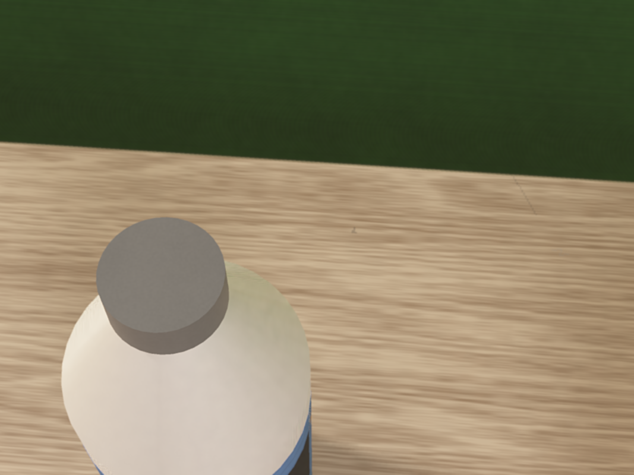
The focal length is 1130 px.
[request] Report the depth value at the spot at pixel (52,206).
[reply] around 49.2 centimeters
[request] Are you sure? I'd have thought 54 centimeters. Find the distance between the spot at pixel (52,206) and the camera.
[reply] around 49.2 centimeters
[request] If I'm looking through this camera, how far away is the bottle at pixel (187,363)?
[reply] around 27.6 centimeters
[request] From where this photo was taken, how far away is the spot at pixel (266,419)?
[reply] around 29.8 centimeters
